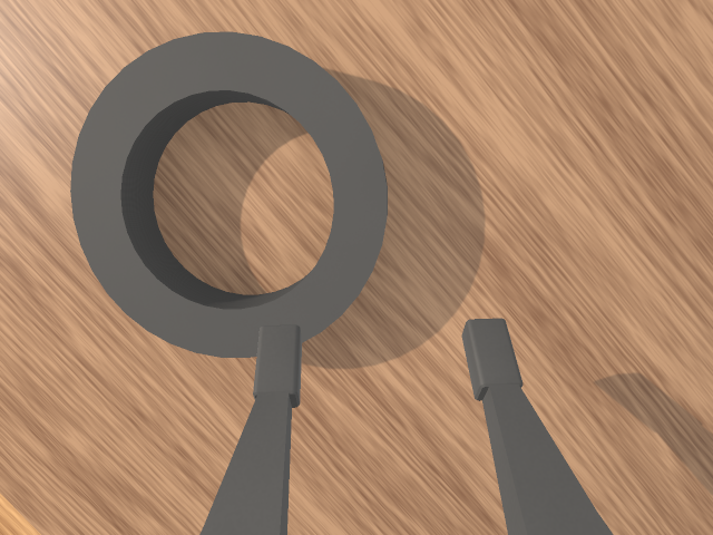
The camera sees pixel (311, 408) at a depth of 208 millimetres.
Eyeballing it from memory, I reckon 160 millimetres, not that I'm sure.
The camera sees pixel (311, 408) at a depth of 208 millimetres.
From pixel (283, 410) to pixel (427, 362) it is 103 millimetres.
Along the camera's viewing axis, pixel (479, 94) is 182 millimetres out.
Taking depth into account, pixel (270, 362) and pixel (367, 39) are 128 millimetres apart.
